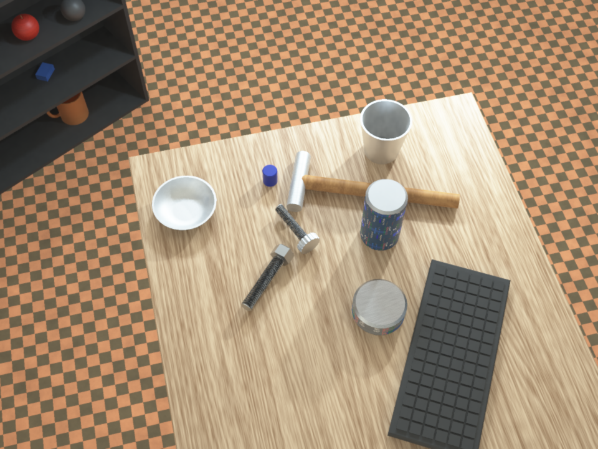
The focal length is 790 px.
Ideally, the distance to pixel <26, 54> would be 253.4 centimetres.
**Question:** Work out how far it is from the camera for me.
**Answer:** About 217.8 centimetres

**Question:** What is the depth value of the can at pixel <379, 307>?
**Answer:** About 123.1 centimetres

